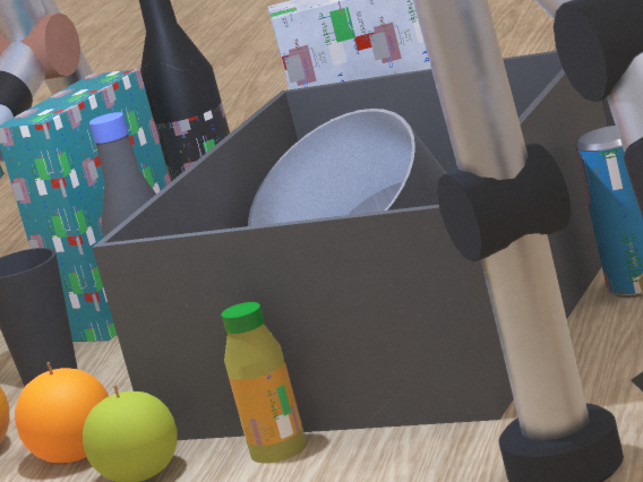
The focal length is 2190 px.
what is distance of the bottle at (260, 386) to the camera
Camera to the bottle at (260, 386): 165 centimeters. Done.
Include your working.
Distance ≈ 165.0 cm (your figure)
So the depth is 165.0 cm.
